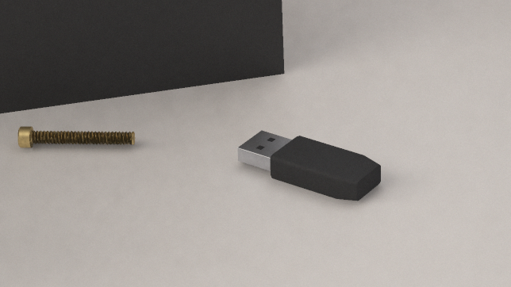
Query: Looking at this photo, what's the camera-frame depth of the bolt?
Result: 23.1 in
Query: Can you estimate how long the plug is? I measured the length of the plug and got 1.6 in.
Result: 1.6 in
